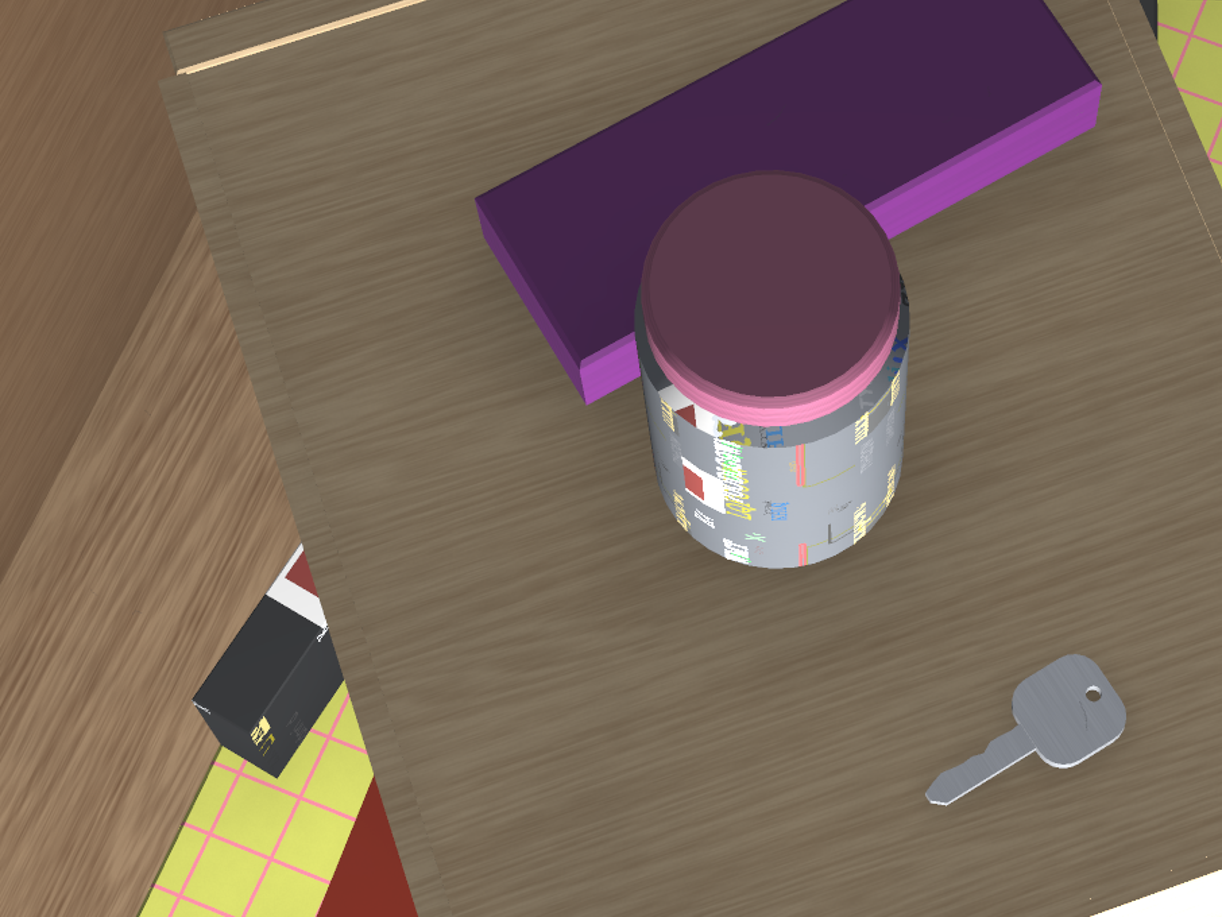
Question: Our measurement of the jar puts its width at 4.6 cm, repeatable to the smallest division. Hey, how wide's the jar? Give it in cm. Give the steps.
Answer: Physical span ≈ 4.6 cm (your figure)
So the width is 4.6 cm.
